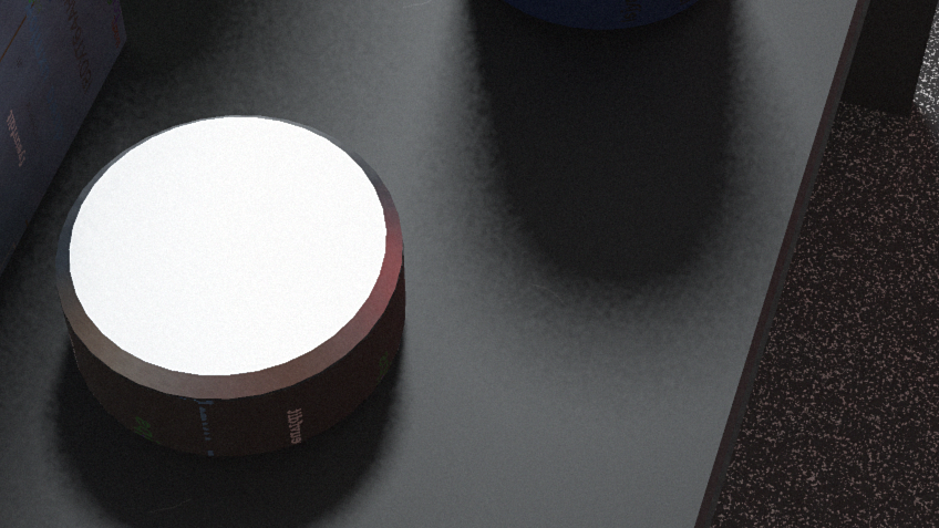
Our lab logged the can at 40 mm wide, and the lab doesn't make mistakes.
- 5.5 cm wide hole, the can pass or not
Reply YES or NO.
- YES.
